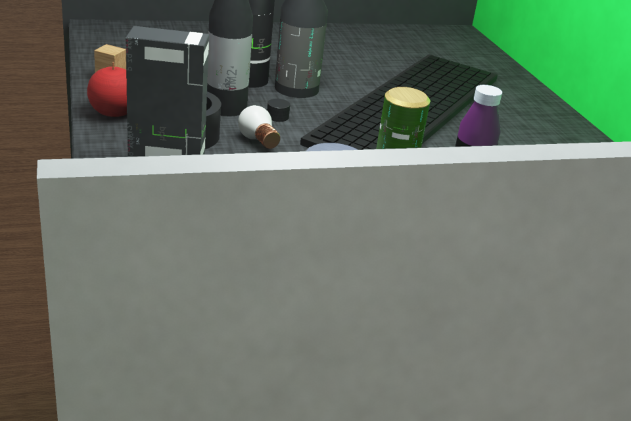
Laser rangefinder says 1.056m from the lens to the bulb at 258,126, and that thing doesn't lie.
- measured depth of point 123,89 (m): 1.07
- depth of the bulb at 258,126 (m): 1.056
